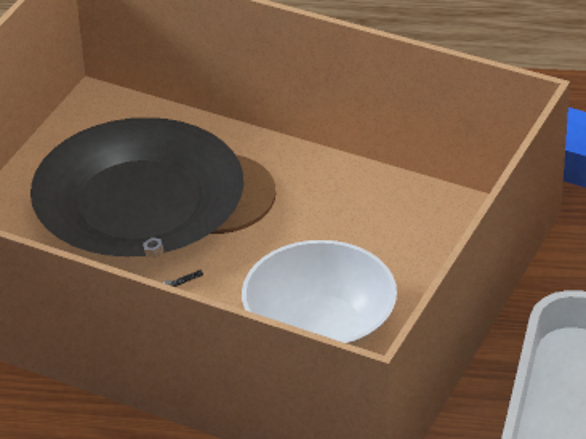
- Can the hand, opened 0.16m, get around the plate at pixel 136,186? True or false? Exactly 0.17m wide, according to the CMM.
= False
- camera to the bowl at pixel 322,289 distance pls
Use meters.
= 1.7
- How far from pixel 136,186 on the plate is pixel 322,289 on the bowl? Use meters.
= 0.19
